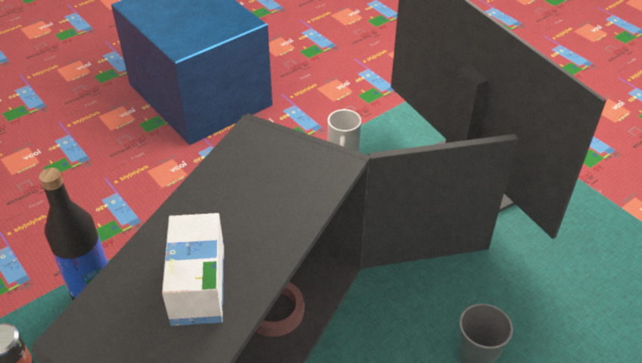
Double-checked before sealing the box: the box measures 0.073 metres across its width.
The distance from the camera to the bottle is 1.109 metres.
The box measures 0.073 metres across.
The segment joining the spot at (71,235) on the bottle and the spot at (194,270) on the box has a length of 0.335 metres.
